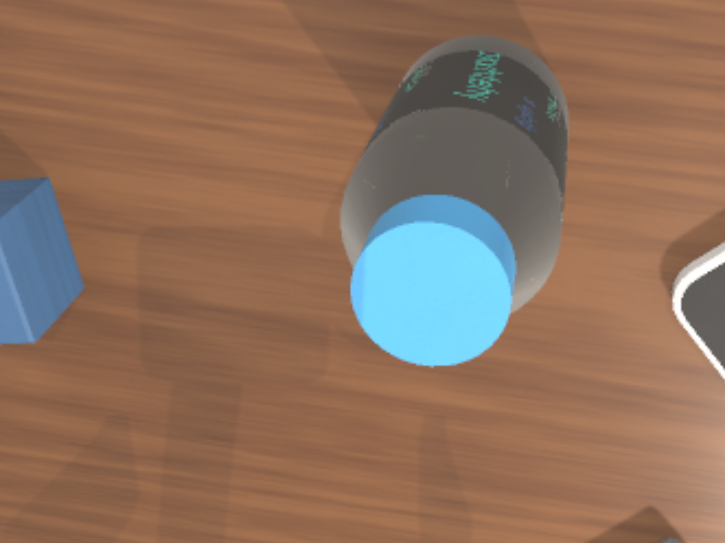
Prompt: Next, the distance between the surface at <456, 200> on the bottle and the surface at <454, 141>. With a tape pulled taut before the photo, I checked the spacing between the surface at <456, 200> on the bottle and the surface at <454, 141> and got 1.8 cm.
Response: 1.8 cm.

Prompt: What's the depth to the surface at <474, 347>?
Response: 22.8 cm.

